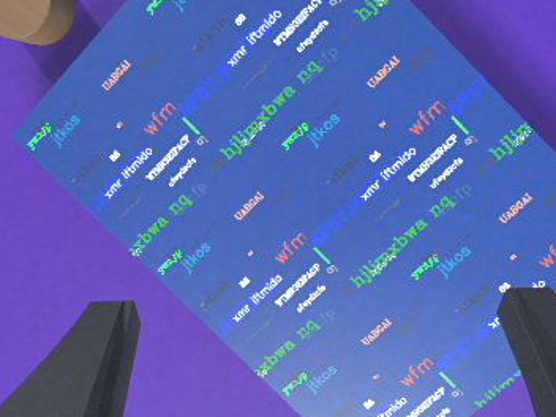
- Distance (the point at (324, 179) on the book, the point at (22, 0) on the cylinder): 13 cm.
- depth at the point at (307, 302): 21 cm.
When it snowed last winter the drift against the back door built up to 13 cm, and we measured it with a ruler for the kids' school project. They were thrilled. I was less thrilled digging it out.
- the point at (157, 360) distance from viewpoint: 24 cm.
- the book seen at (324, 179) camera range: 20 cm.
